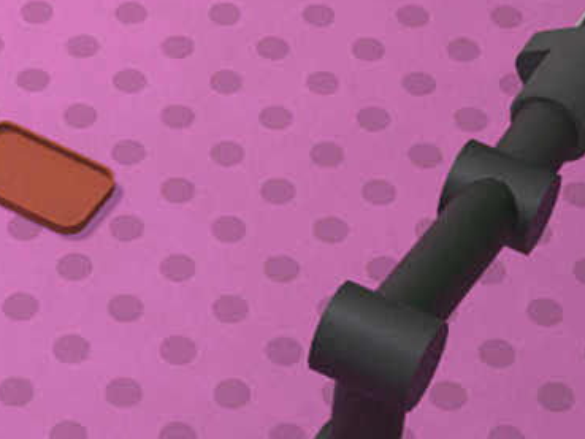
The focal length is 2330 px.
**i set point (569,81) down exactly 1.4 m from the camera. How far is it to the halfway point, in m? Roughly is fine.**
That would be 0.7 m.

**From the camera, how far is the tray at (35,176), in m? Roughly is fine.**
The camera is 1.6 m from the tray at (35,176).

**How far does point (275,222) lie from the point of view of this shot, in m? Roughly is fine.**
1.6 m from the camera.

